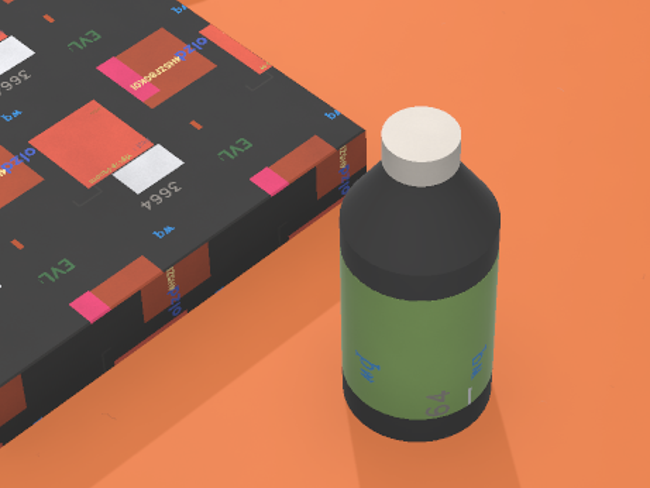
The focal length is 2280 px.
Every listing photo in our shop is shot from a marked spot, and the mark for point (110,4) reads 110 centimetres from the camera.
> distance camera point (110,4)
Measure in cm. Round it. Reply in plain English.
110 centimetres from the camera.
